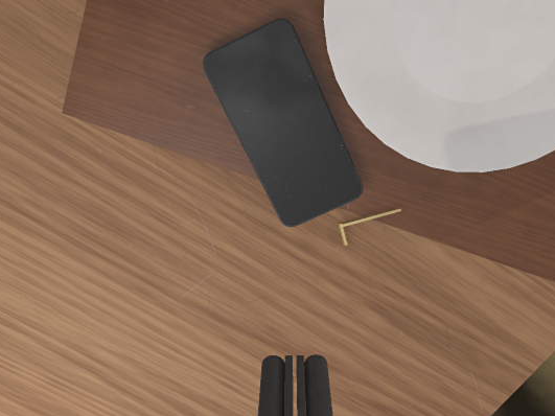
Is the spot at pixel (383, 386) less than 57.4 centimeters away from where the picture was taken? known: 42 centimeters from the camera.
yes

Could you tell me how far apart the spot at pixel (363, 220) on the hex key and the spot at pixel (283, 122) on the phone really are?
8.8 centimeters

